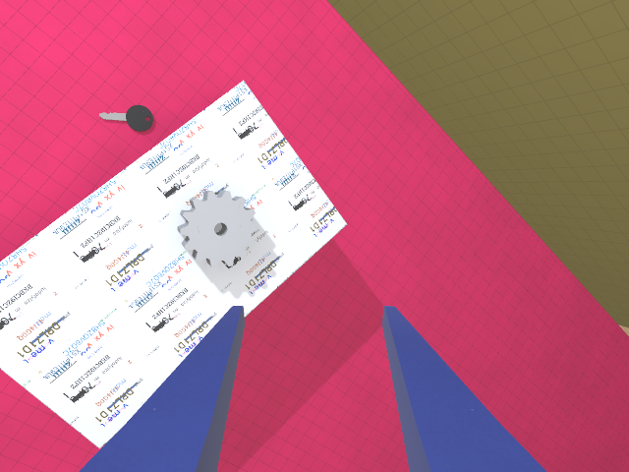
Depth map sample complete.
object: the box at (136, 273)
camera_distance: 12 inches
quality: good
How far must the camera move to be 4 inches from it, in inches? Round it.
8 inches
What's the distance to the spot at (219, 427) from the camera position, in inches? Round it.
4 inches
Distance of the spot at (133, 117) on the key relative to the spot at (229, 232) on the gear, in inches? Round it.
6 inches
